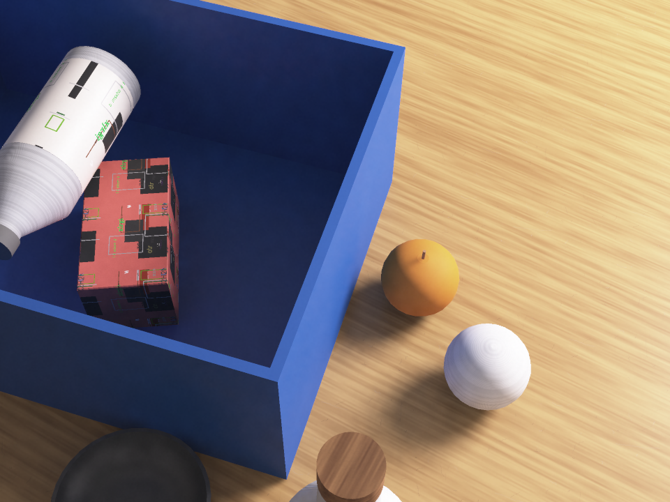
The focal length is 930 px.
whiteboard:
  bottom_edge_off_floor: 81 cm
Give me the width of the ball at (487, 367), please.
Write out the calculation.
Depth ≈ 70.7 cm
Endpoints: (444, 366), (530, 366)
Apparent size = 530 - 444 = 86 px
Physical size = depth * apparent size / focal length = 70.7 * 86 / 930 = 6.5 cm
